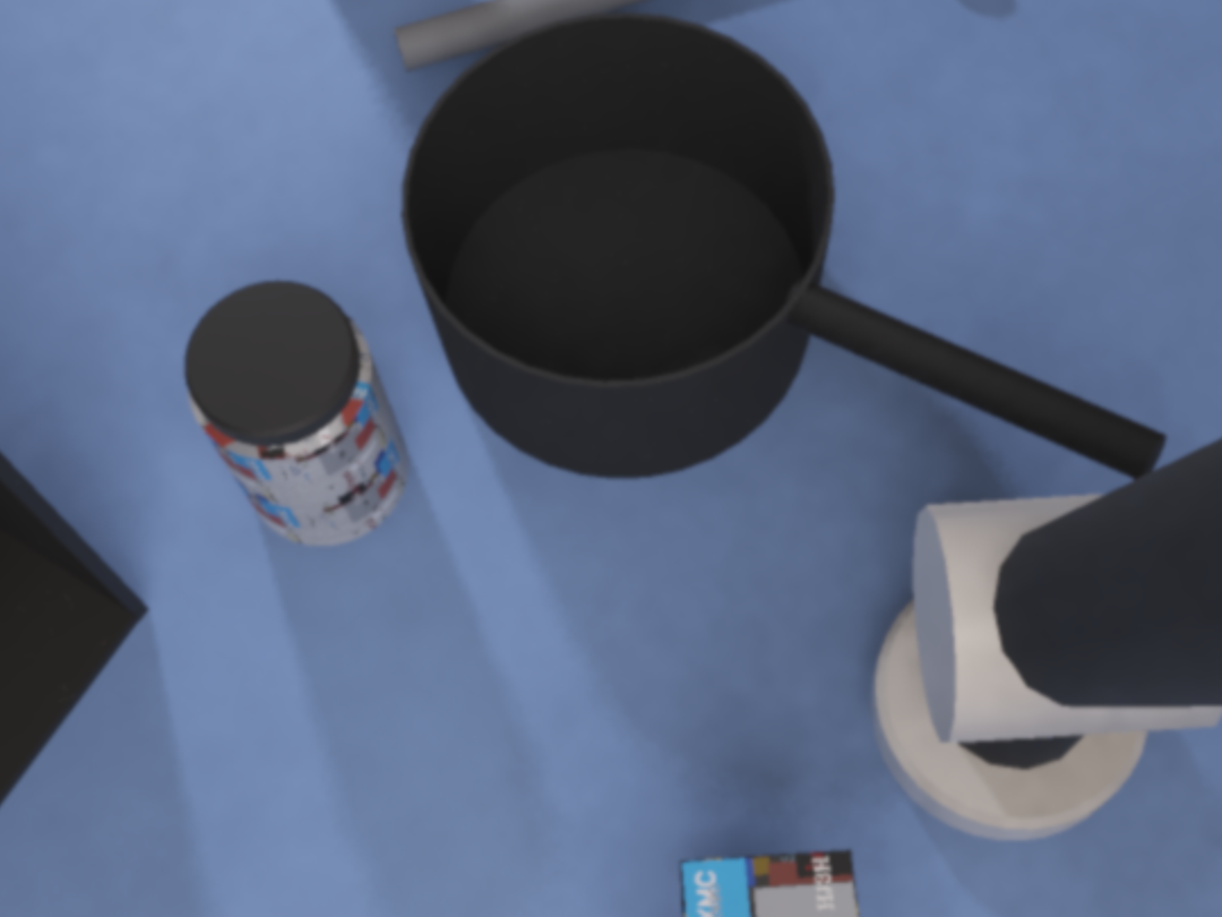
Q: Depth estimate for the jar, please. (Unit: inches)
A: 29
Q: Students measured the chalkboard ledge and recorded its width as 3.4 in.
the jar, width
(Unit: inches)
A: 3
